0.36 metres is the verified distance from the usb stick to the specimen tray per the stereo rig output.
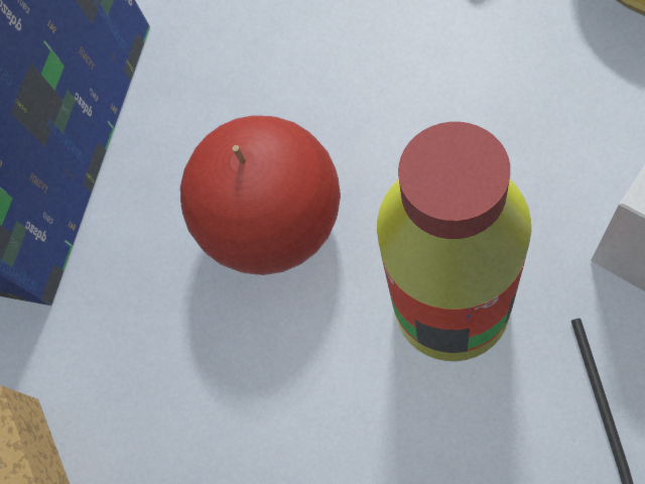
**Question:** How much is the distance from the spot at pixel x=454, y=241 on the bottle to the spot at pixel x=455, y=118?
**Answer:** 0.15 metres

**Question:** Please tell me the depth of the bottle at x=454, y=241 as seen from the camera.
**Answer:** 0.213 metres

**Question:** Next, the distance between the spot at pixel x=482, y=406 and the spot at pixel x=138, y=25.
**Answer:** 0.251 metres

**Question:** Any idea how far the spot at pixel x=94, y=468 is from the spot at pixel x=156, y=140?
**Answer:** 0.155 metres

